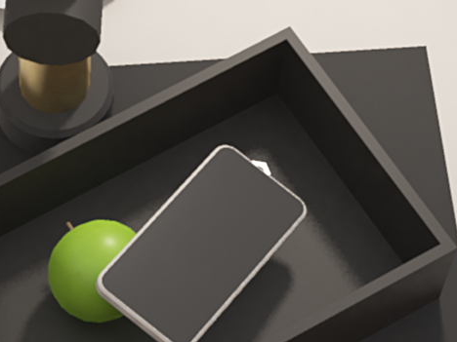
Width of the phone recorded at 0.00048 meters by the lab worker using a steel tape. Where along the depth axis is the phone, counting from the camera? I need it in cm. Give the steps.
0.00048 meters can't be right, so I'll go by the picture.
Physical size ≈ 7.6 cm
Endpoints: (158, 211), (244, 286)
Apparent size = √((244 − 158)² + (286 − 211)²) = 114 px
Focal length ≈ 2210 px
Distance = focal length × physical size ÷ apparent size = 2210 × 7.6 ÷ 114 = 147.3 cm
